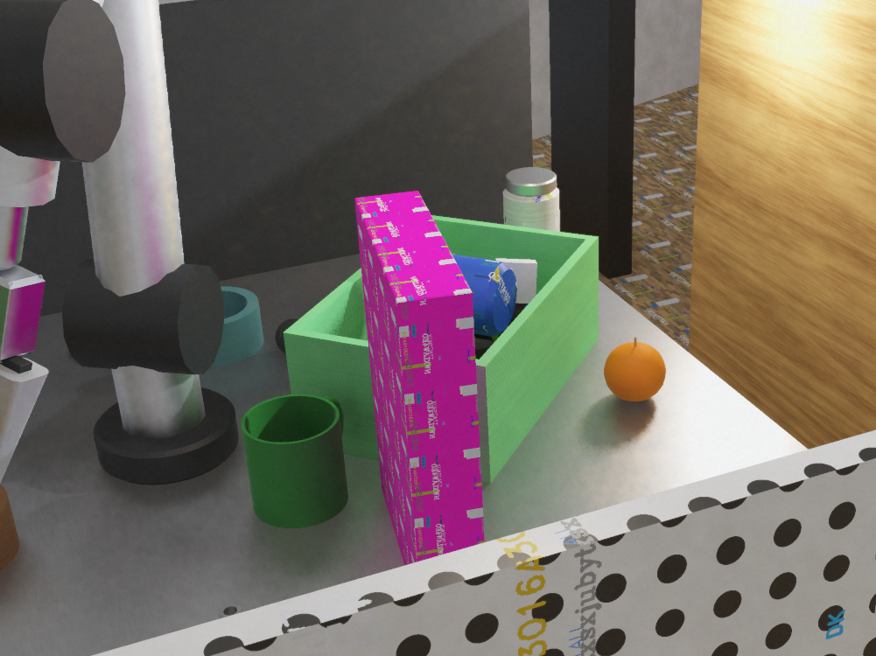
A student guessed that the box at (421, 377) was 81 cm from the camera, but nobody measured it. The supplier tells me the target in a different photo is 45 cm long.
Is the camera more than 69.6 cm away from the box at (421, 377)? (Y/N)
Y
